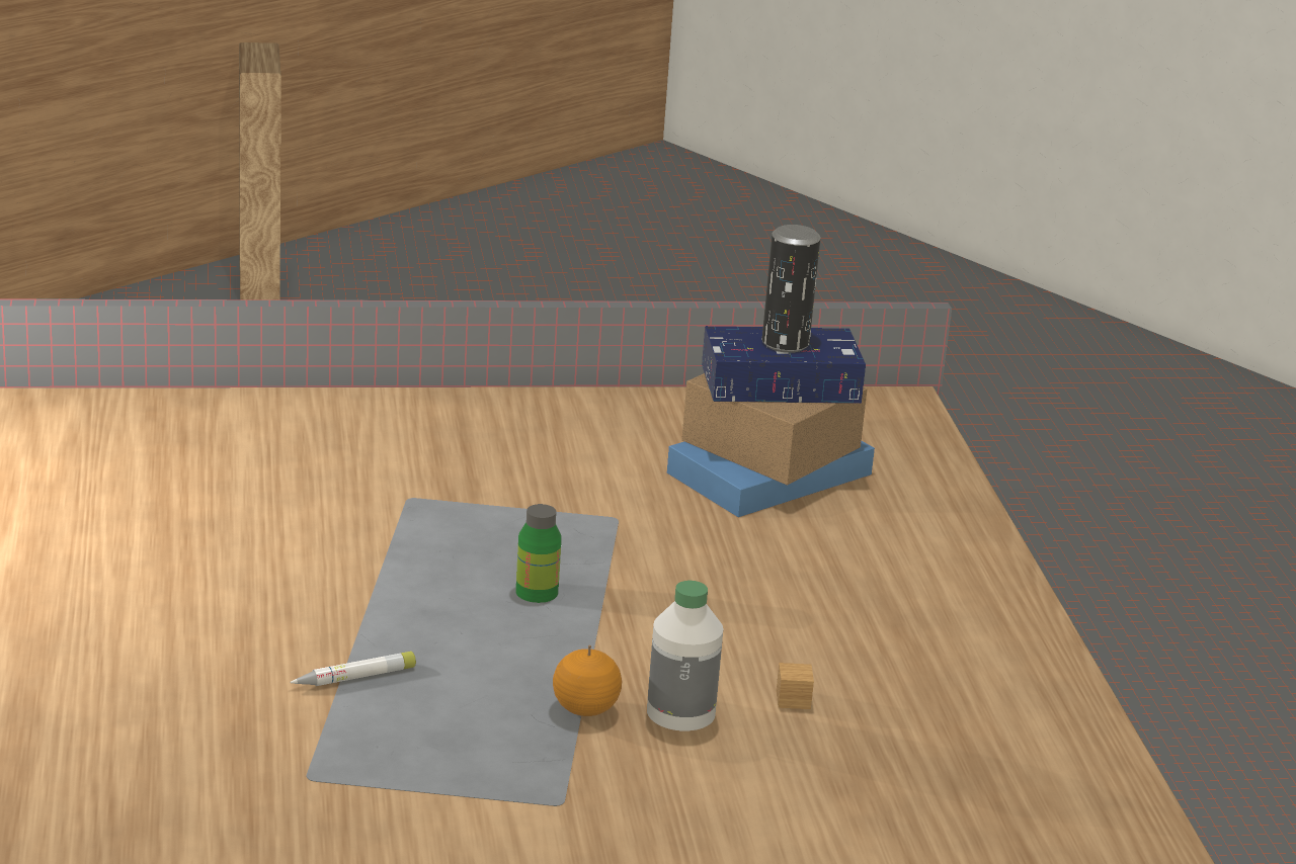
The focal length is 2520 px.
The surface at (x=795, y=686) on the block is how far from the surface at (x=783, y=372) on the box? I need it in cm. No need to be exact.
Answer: Around 47 cm.
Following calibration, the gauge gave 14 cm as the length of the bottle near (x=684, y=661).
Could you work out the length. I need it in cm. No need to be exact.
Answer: 14 cm.
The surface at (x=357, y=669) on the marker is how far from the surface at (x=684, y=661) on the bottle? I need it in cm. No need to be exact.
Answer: Around 31 cm.
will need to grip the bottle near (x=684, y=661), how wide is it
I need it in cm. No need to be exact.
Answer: Around 6 cm.
